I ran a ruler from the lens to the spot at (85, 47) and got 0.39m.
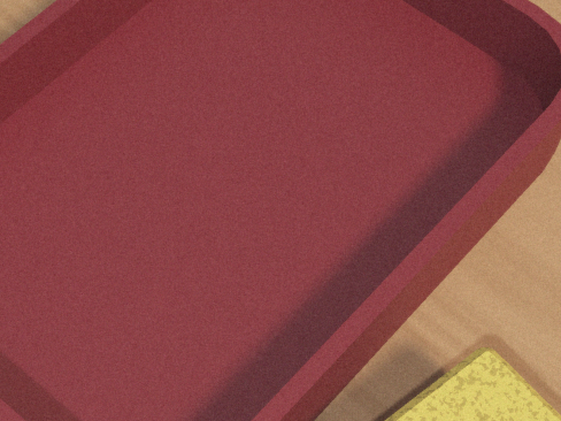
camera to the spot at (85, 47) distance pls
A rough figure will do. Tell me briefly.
Along the camera's viewing axis, the spot at (85, 47) is 0.39m out.
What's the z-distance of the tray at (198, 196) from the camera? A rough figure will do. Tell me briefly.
The range from the camera to the tray at (198, 196) is 0.37m.
